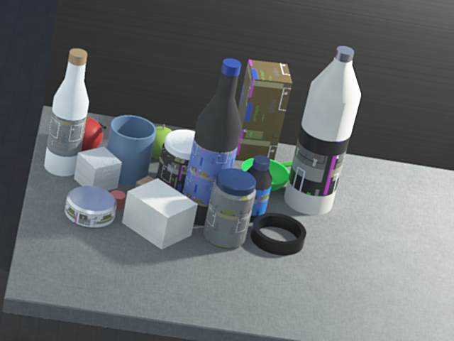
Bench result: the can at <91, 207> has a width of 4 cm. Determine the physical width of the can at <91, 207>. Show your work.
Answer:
Physical span ≈ 4.0 cm, as given
There's nothing to calculate: the width is 4.0 cm.
